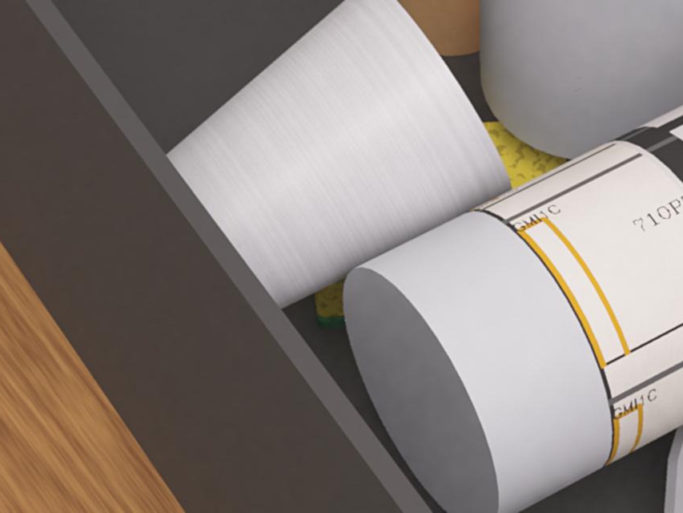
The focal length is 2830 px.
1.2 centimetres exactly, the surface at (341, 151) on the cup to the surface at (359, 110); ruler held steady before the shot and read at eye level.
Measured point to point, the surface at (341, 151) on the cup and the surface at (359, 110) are 1.2 centimetres apart.
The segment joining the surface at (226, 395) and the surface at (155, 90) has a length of 20.9 centimetres.
